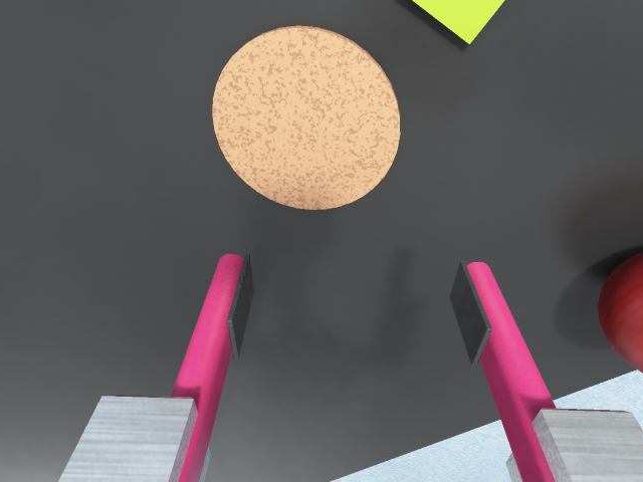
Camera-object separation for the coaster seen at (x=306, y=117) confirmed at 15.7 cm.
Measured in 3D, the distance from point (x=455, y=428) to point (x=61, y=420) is 38.5 cm.
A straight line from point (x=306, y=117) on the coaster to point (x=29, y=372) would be 35.2 cm long.
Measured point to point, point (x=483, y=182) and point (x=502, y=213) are 1.9 cm apart.
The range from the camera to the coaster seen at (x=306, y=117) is 15.7 cm.
